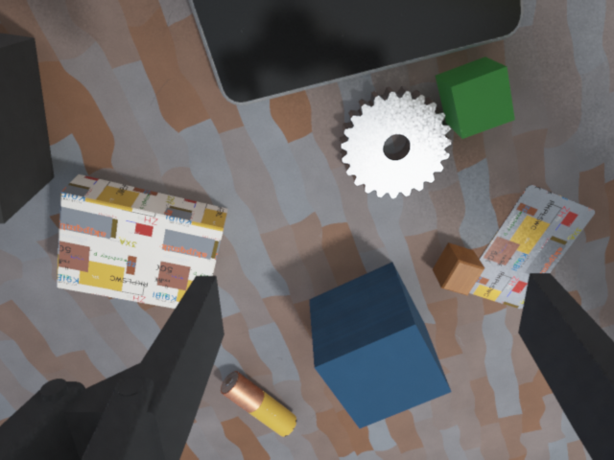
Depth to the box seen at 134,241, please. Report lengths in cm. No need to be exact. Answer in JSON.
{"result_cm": 26}
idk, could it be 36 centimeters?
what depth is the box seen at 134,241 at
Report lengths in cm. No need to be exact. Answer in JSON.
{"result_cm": 26}
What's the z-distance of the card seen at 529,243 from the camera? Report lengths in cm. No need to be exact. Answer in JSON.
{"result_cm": 30}
